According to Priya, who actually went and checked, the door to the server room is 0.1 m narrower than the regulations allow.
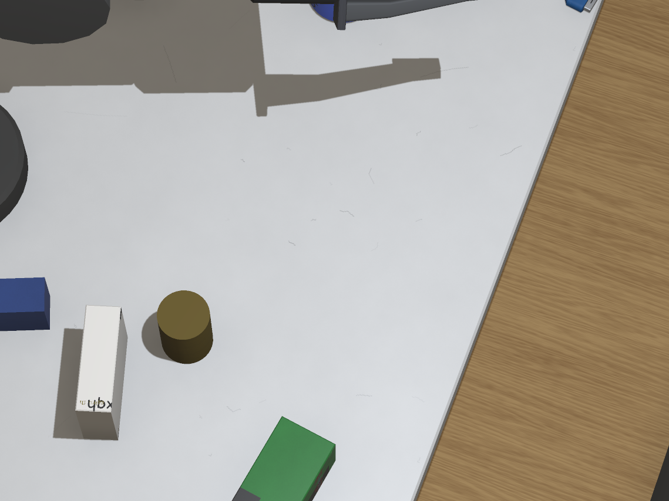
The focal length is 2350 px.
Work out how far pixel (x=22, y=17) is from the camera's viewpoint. approximately 1.58 m
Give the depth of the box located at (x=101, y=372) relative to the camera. approximately 1.79 m
